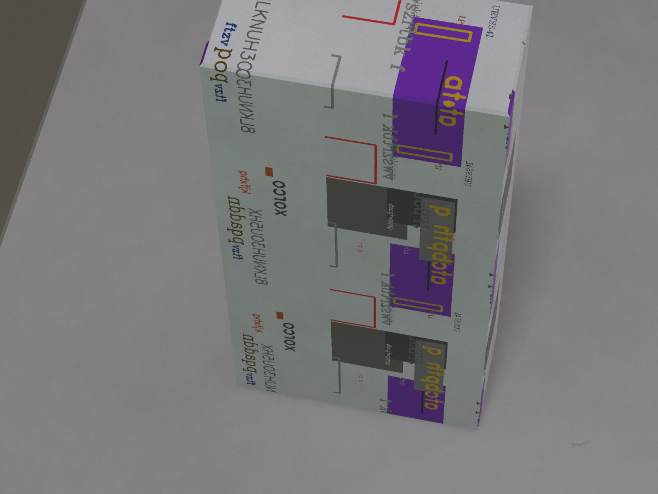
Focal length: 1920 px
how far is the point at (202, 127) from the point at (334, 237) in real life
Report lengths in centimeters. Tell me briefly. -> 16.5 cm or so.
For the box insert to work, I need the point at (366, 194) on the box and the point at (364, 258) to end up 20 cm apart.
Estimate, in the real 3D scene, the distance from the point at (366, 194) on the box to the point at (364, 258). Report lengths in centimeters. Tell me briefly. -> Just about 3.4 cm.
